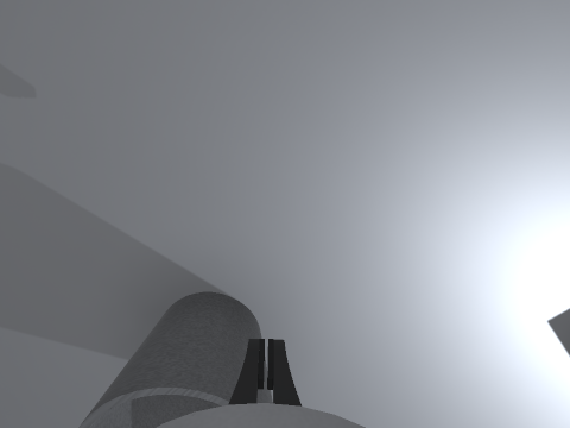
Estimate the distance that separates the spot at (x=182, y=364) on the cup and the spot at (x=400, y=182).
5.3 in
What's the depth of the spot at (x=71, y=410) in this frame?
11.1 in
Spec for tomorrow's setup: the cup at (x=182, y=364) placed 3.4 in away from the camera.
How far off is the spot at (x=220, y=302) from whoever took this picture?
9.6 in
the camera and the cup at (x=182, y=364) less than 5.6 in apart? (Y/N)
N
